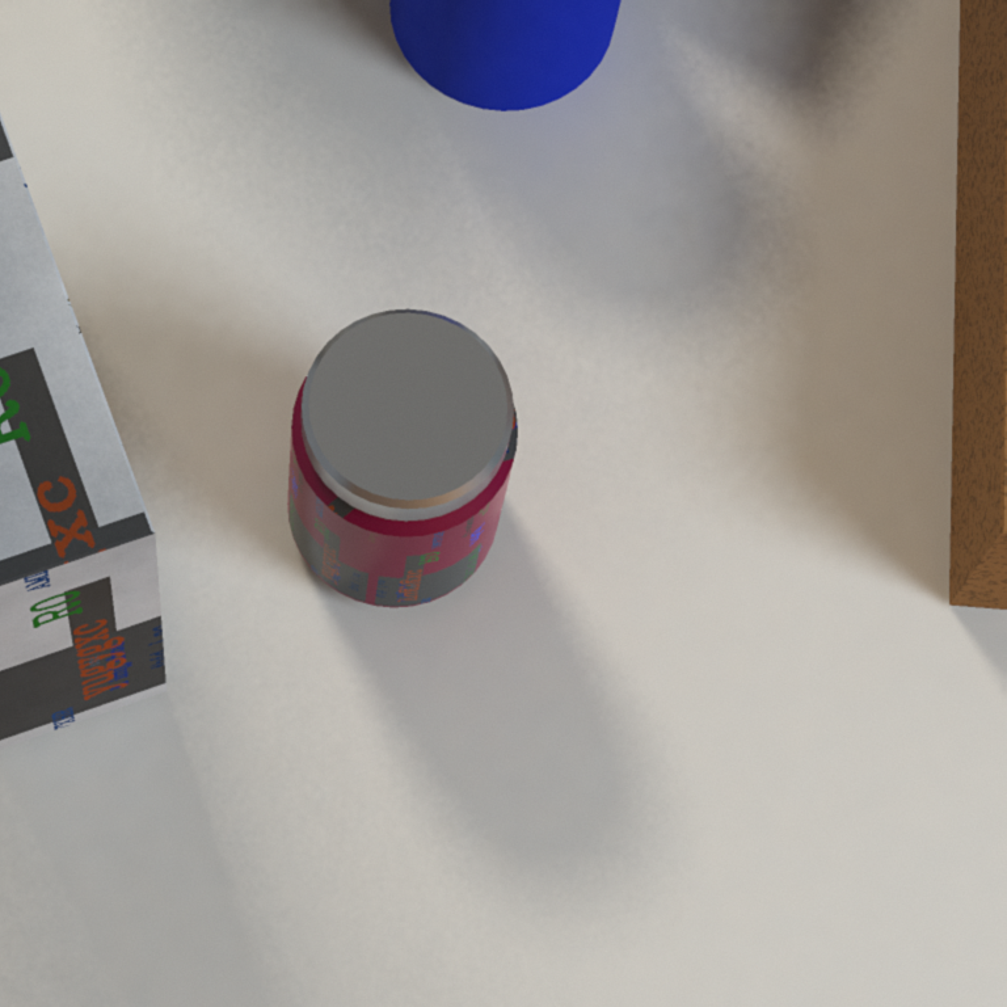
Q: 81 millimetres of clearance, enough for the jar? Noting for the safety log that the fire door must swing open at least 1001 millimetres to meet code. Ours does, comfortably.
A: Yes.
